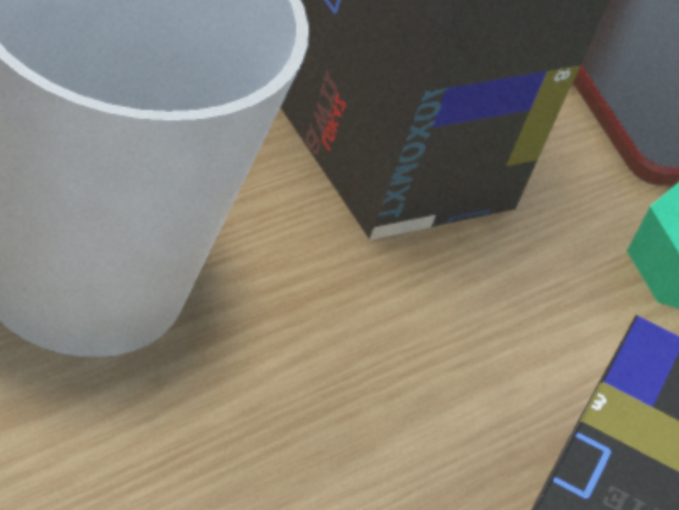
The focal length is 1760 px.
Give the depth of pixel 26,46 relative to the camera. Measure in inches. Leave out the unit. 18.6
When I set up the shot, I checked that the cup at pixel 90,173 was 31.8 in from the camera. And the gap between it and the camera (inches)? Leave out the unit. 31.8
